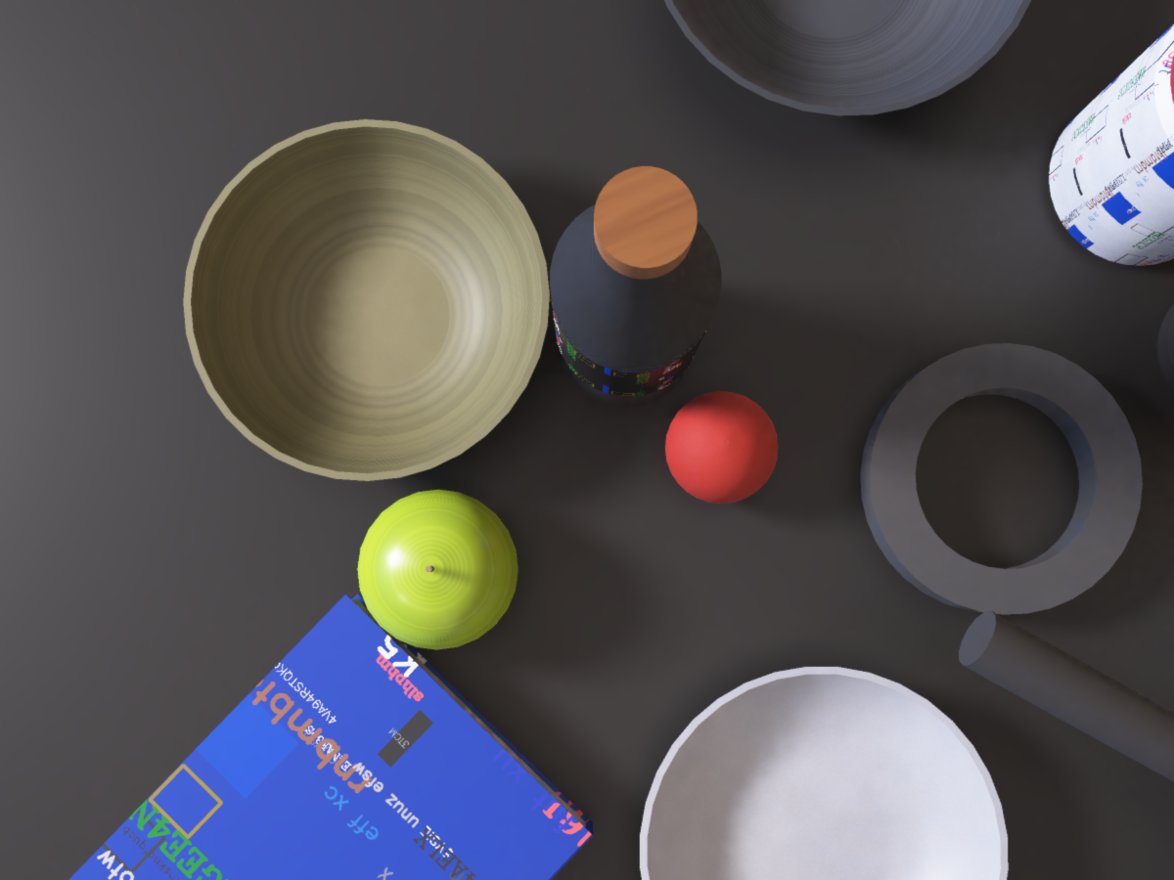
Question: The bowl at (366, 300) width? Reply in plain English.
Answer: The bowl at (366, 300) has a width of 5.8 inches.

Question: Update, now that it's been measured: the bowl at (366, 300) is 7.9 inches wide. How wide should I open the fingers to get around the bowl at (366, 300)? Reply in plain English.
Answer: The span of the bowl at (366, 300) from edge to edge is 7.9 inches.

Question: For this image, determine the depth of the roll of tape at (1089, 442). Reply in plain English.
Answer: The range from the camera to the roll of tape at (1089, 442) is 34.8 inches.

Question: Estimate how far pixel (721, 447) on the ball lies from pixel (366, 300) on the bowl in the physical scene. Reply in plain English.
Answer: Measured point to point, pixel (366, 300) on the bowl and pixel (721, 447) on the ball are 9.1 inches apart.

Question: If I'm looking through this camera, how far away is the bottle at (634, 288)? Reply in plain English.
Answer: The bottle at (634, 288) has a depth from the camera of 25.8 inches.

